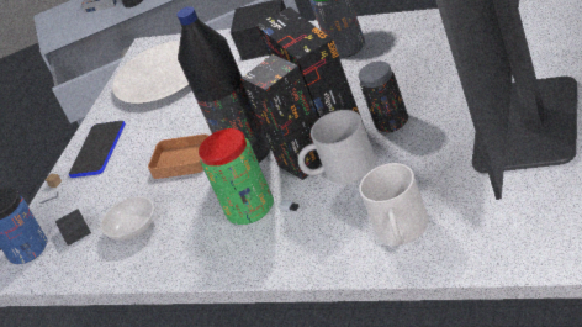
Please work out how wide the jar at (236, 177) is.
0.3 ft
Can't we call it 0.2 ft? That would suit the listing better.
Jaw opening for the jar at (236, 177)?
0.3 ft
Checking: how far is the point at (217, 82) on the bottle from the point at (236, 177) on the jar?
0.6 ft
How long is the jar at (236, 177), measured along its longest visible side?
0.5 ft
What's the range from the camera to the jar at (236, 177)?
6.3 ft
